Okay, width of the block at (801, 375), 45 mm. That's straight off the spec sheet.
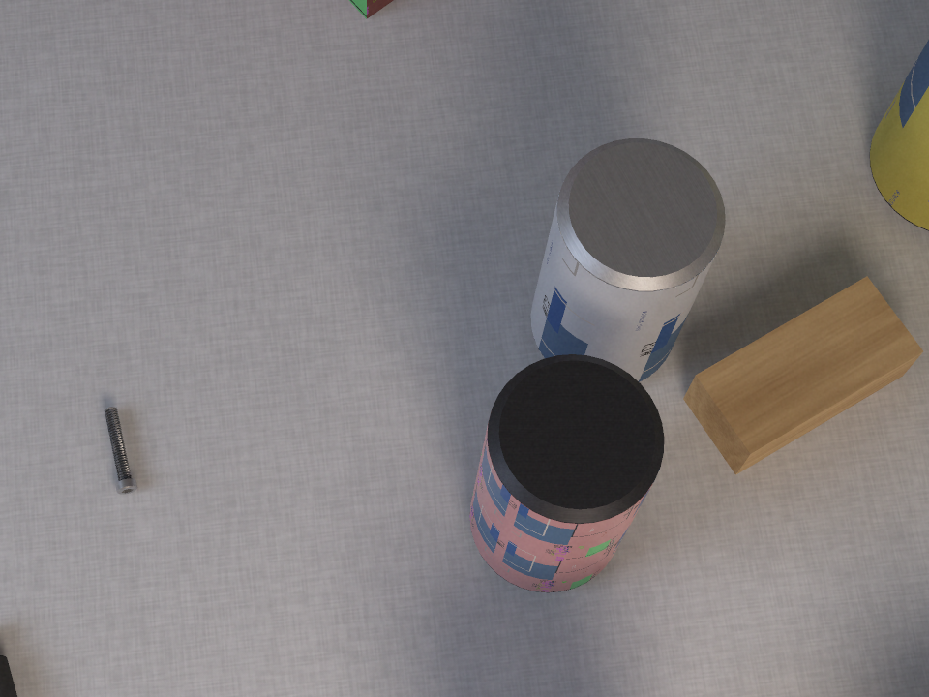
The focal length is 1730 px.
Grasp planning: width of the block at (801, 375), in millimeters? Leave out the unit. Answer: 45
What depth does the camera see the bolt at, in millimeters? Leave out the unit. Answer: 762
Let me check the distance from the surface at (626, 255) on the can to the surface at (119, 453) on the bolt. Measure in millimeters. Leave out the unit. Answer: 244
